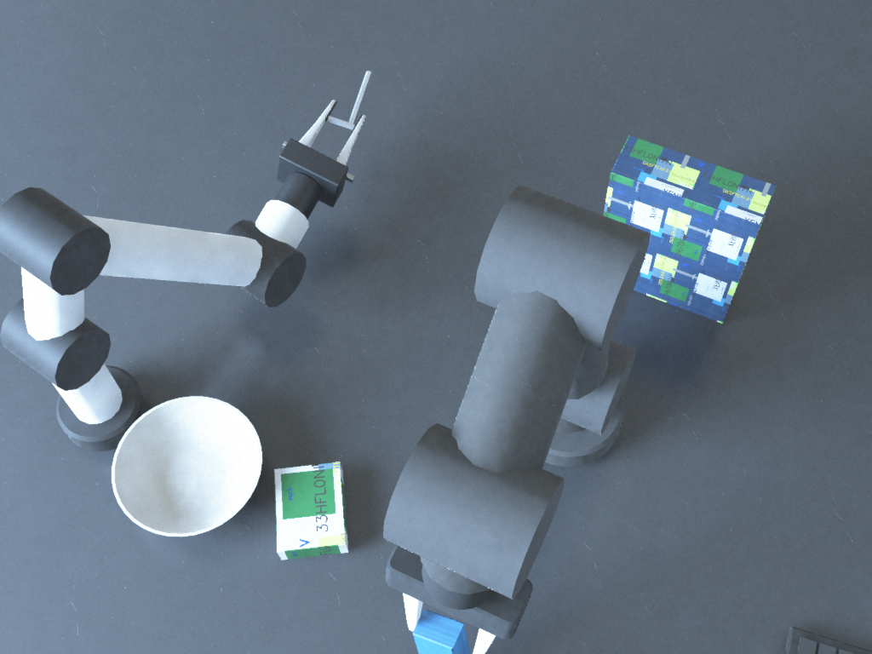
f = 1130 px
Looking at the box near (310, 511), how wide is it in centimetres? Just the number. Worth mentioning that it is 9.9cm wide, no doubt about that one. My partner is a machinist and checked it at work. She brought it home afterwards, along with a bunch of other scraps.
9.9

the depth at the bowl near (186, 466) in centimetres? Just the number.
169.4

